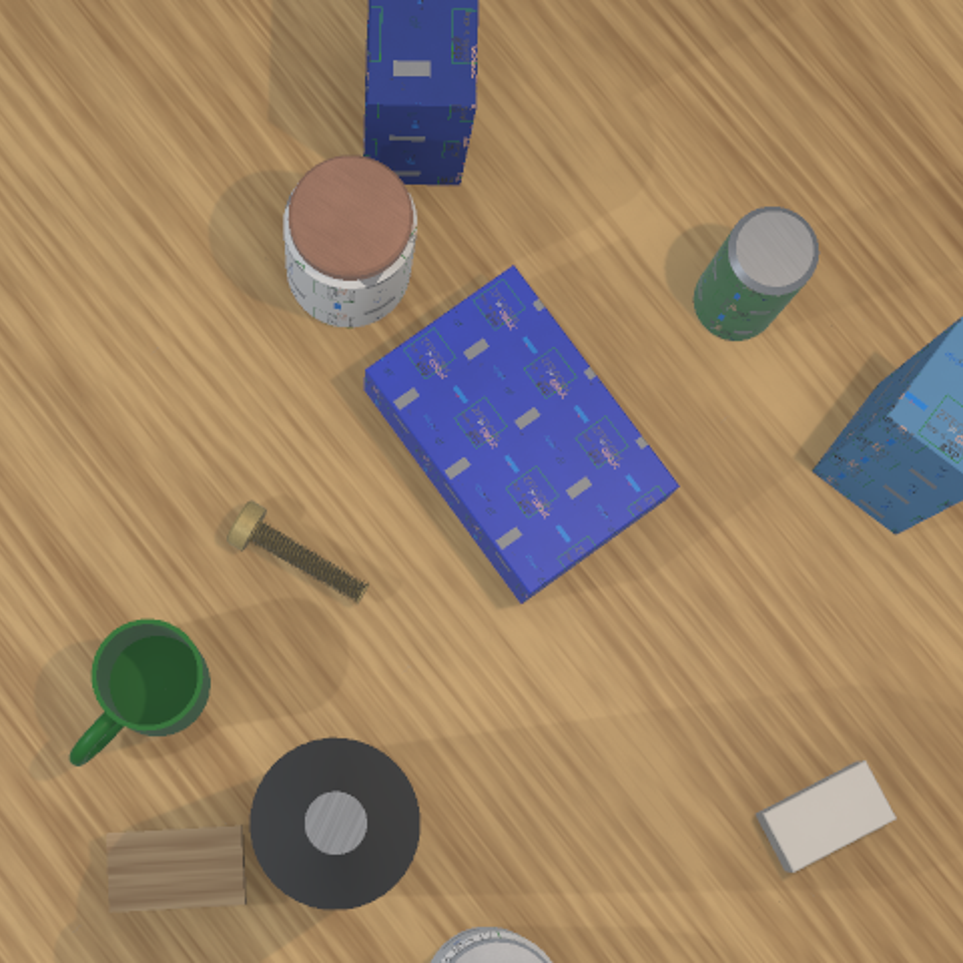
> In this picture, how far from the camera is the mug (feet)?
Around 4.6 ft.
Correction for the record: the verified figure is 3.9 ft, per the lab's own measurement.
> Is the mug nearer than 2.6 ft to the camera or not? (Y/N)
N.
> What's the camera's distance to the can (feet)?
Around 3.6 ft.
